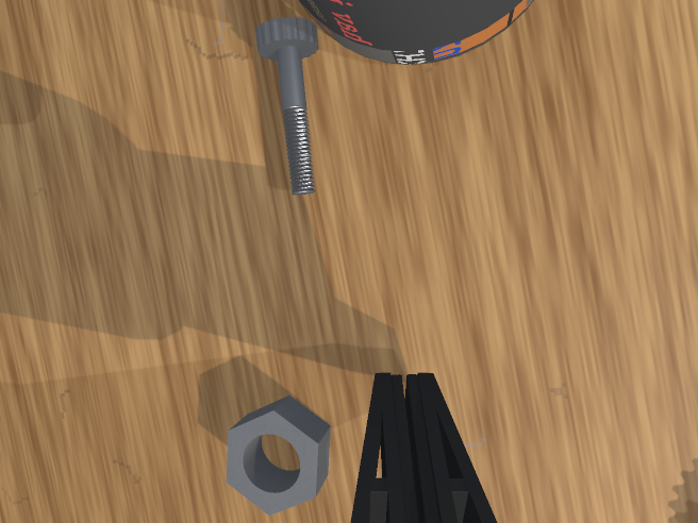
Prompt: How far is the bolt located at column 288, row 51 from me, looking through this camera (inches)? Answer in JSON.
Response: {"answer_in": 4}

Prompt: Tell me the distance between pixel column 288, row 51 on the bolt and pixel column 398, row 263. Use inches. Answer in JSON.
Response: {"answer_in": 1.8}

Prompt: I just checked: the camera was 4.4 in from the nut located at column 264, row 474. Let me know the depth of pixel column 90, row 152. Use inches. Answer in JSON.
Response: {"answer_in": 4.8}

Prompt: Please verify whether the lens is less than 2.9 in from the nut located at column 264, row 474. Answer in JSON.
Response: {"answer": false}

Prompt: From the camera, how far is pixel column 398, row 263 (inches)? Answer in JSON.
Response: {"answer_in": 4.3}

